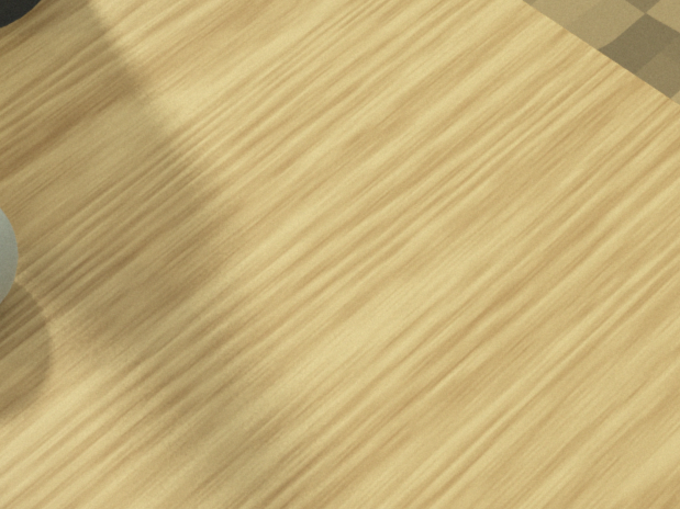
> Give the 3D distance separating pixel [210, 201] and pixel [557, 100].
0.11m
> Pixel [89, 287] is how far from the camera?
0.441m
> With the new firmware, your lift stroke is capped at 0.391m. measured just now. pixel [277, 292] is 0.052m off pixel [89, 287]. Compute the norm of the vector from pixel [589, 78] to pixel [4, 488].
0.214m
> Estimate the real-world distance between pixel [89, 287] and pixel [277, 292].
0.052m
